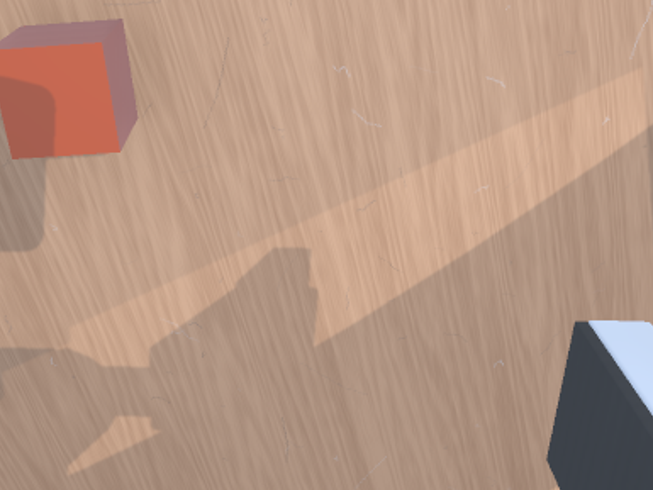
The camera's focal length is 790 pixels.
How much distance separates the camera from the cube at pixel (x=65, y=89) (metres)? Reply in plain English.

Measured from the camera, the cube at pixel (x=65, y=89) is 0.184 m away.

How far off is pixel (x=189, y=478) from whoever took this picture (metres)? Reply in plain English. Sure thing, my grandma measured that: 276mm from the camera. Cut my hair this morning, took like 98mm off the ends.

The distance between the lens and pixel (x=189, y=478) is 0.276 m.

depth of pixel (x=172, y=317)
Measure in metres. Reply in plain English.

In camera coordinates, pixel (x=172, y=317) has a depth of 0.246 m.

